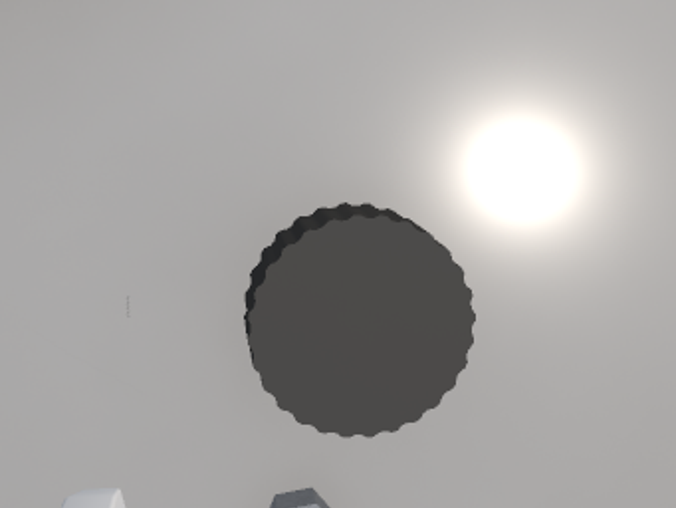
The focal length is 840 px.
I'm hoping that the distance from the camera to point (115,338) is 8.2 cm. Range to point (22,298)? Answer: About 19 cm from the camera.
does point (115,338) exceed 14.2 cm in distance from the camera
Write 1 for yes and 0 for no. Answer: 1
